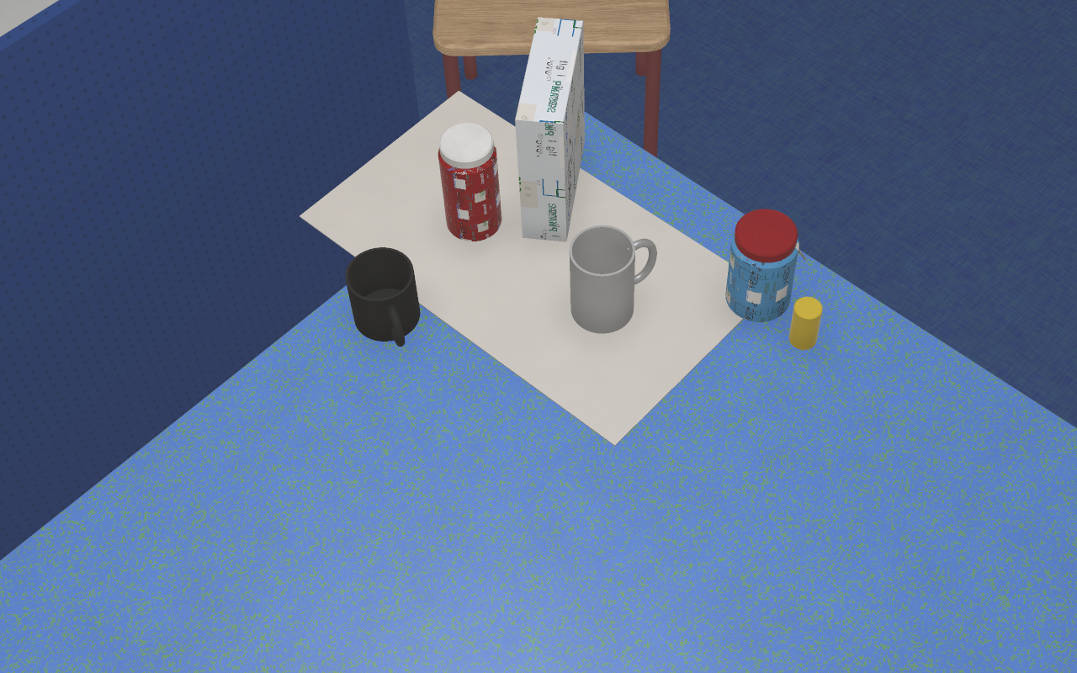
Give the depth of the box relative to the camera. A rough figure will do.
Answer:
1.8 metres
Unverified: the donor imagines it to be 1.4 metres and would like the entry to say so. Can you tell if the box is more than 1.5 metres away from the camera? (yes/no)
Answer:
yes
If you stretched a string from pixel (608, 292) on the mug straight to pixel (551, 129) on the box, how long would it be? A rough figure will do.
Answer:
0.2 metres
